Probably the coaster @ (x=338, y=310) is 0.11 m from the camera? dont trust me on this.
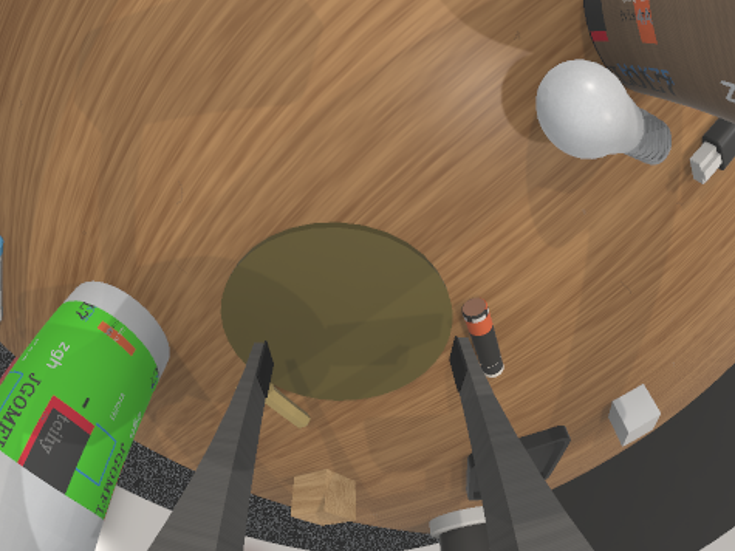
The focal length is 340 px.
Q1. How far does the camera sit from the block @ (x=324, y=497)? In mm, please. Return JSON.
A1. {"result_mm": 201}

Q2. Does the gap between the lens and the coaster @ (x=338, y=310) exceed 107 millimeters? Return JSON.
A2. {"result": true}

